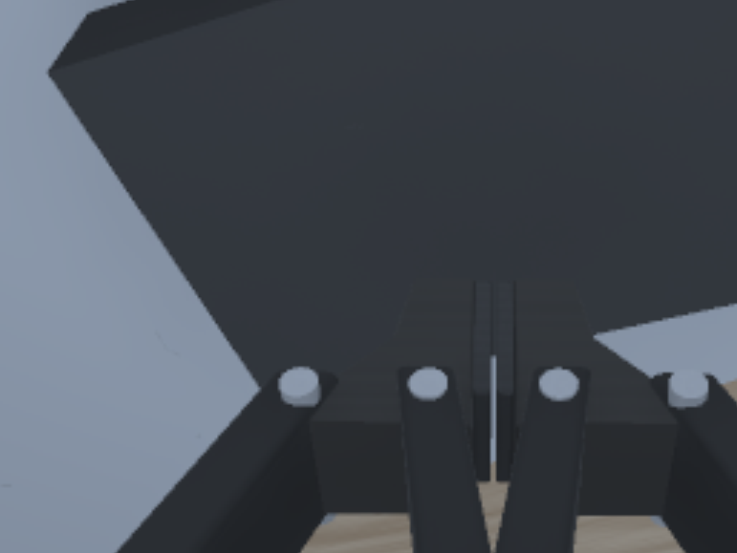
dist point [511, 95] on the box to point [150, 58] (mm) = 54
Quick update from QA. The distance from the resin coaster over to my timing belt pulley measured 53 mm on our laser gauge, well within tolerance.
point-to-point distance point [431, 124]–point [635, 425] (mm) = 62
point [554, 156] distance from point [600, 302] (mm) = 31
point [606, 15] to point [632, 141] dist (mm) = 22
